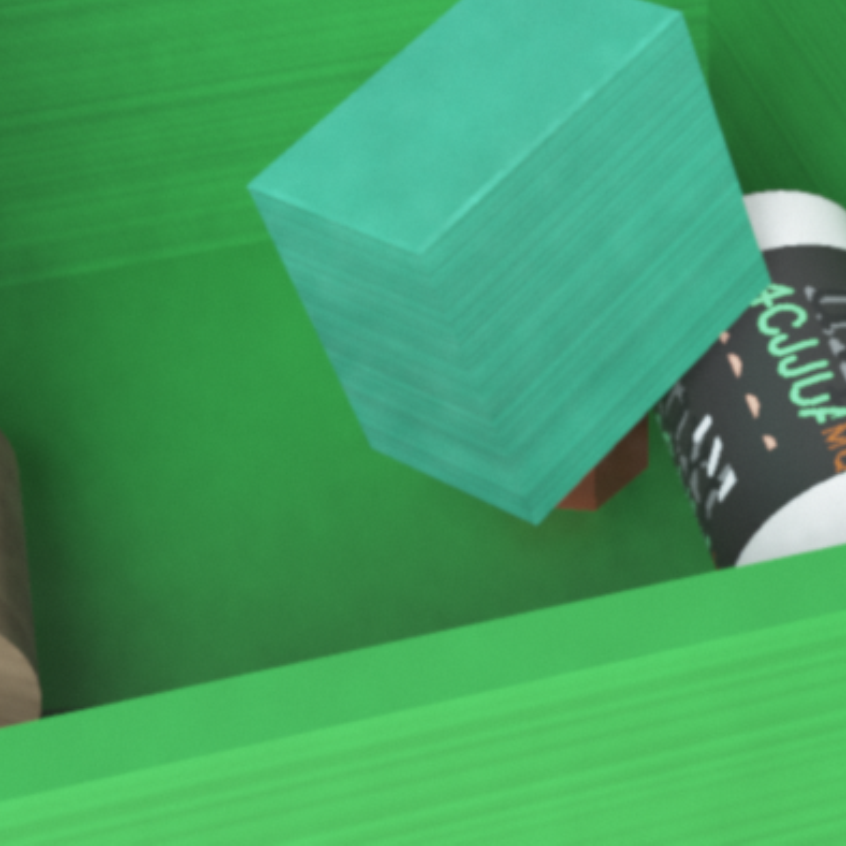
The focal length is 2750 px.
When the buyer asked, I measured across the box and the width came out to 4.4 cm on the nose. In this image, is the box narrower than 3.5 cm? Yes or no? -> no
